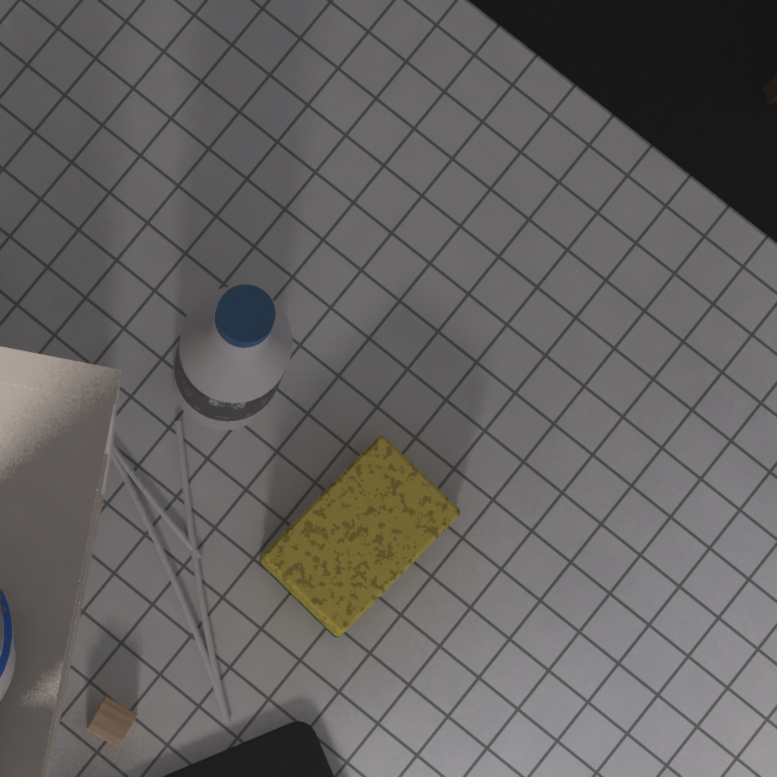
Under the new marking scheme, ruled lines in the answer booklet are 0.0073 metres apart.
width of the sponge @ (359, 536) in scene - 0.06 metres
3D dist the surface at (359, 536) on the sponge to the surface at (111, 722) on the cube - 0.17 metres
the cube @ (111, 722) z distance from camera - 1.87 metres
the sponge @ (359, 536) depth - 1.87 metres
